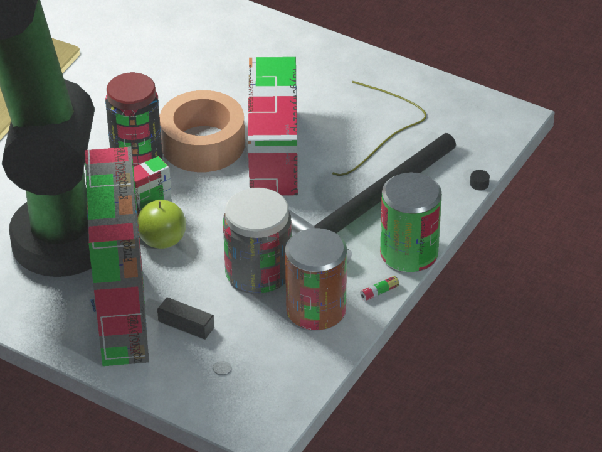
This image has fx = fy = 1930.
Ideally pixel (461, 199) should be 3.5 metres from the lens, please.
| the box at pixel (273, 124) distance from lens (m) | 2.5 |
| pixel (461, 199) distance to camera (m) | 2.5 |
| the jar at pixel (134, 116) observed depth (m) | 2.5 |
